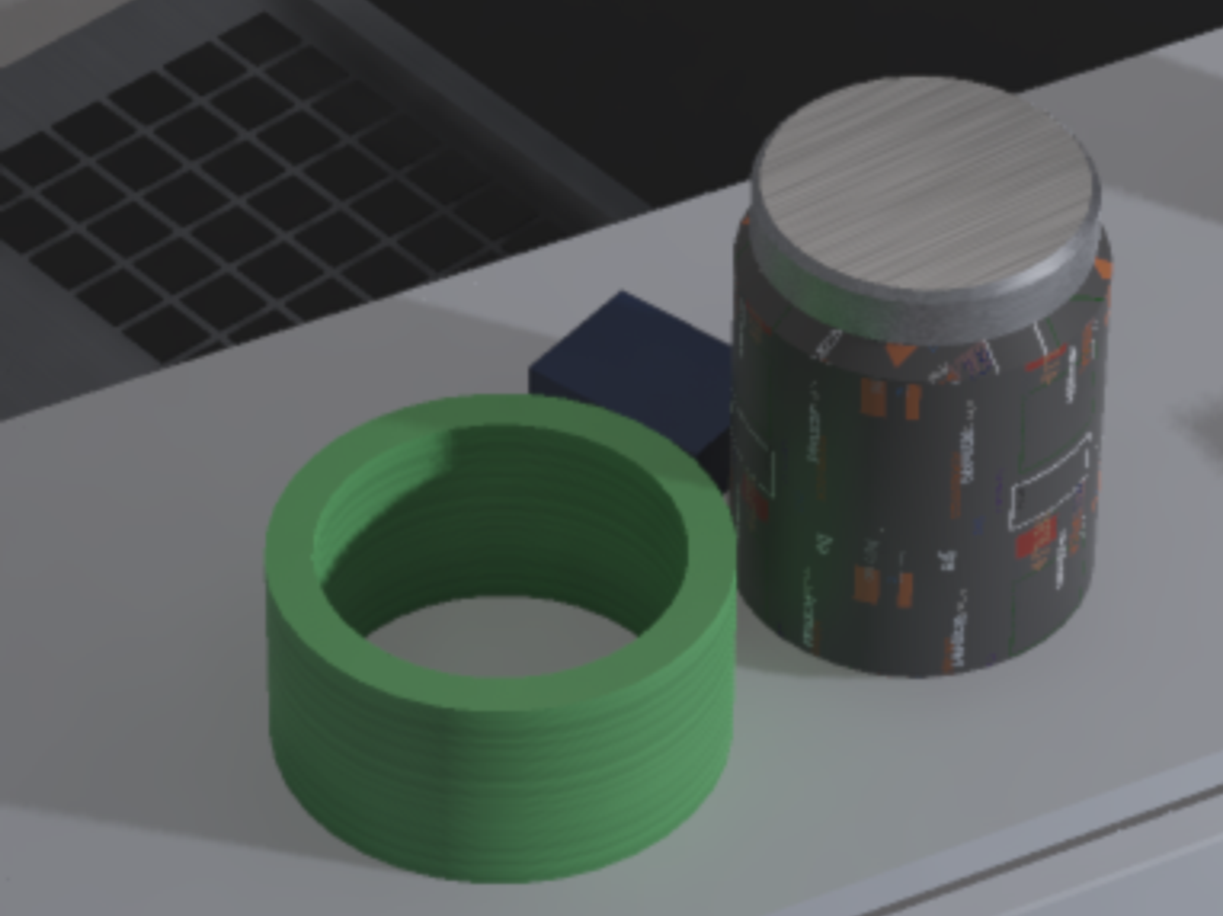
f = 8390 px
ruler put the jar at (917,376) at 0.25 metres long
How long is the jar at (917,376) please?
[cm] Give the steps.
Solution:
True size = 25.0 cm (your figure)
So the length is 25.0 cm.
